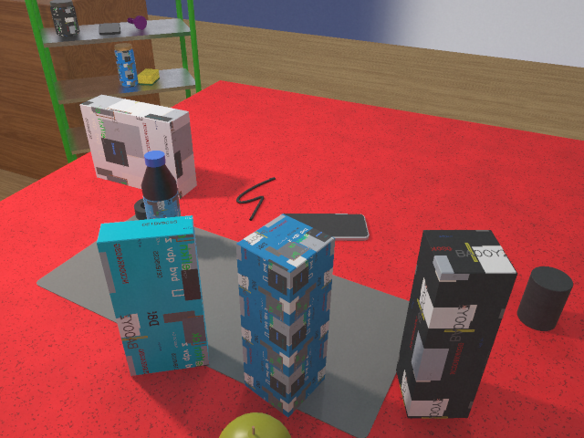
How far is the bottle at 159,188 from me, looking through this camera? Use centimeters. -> Approximately 74 centimetres.
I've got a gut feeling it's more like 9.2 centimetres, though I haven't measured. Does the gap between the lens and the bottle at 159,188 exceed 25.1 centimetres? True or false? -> True.
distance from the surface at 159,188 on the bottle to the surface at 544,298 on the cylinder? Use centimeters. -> Approximately 55.6 centimetres.
